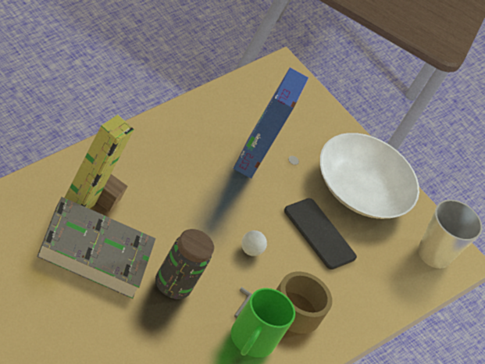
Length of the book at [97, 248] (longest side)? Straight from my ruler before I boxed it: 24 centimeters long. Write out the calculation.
Physical size ~ 24.0 cm, as given
So the length is 24.0 cm.
